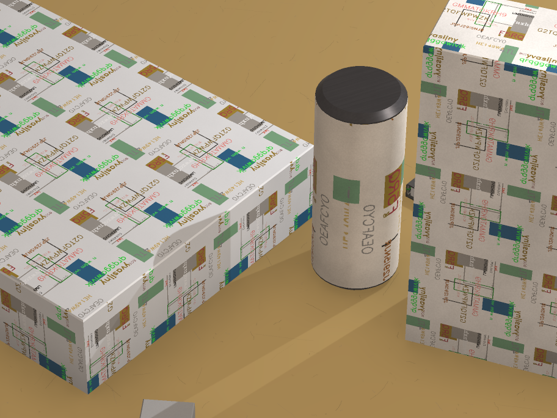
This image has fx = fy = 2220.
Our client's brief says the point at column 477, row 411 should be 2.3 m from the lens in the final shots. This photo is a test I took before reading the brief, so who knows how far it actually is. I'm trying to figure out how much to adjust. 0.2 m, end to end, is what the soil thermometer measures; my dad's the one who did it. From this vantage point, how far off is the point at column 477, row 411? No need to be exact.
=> 1.3 m
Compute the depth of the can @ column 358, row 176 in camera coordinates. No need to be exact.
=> 1.3 m
